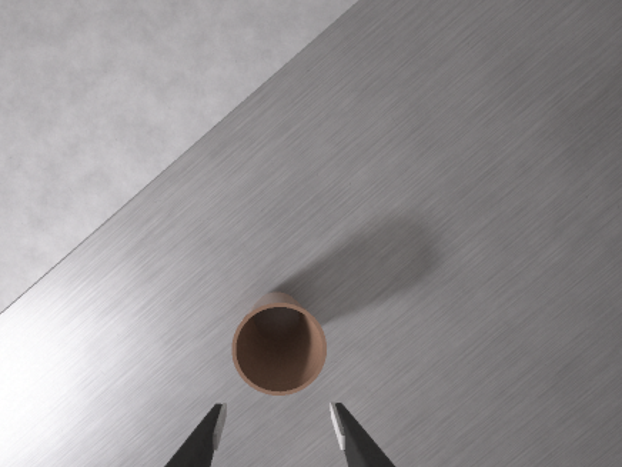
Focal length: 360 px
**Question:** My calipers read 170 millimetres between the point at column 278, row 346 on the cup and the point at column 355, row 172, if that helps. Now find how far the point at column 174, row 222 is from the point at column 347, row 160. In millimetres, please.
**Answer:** 165

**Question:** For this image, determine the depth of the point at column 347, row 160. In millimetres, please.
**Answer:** 327

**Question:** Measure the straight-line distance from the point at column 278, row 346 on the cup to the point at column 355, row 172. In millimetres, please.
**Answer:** 170

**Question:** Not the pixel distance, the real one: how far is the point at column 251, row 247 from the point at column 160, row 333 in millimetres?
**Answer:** 116

